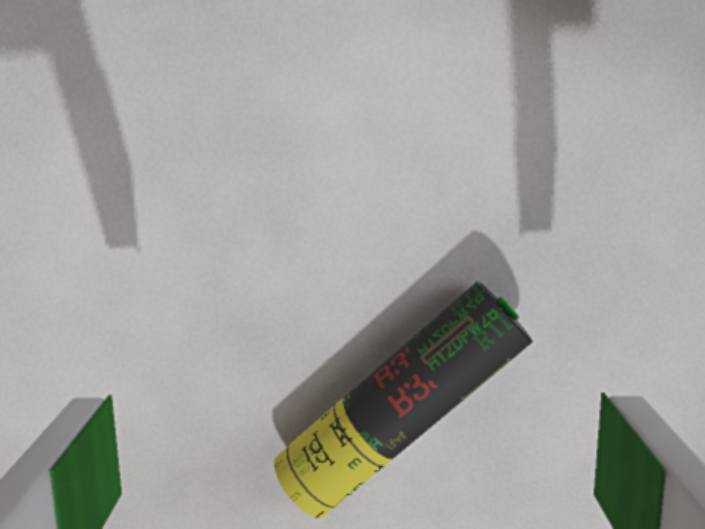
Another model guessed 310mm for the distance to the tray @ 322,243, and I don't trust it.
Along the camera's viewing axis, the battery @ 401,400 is 161mm out.
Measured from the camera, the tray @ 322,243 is 169mm away.
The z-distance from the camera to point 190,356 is 176mm.
